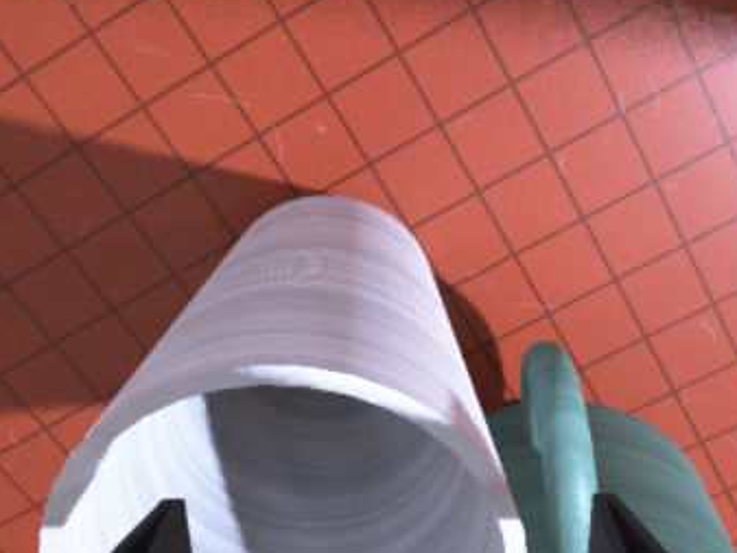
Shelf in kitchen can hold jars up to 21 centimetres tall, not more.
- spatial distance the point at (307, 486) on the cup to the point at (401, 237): 6 centimetres
